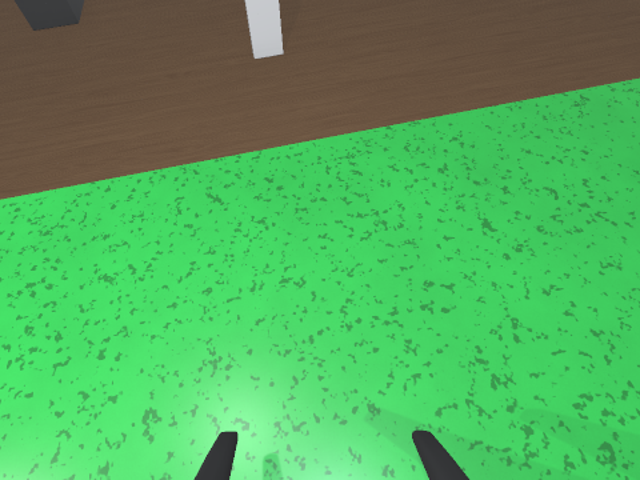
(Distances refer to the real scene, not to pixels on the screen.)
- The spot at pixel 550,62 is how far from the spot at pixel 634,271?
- 172.9 cm
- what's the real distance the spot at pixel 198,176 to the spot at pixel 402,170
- 15 cm
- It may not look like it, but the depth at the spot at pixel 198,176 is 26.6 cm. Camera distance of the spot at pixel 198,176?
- 26.6 cm
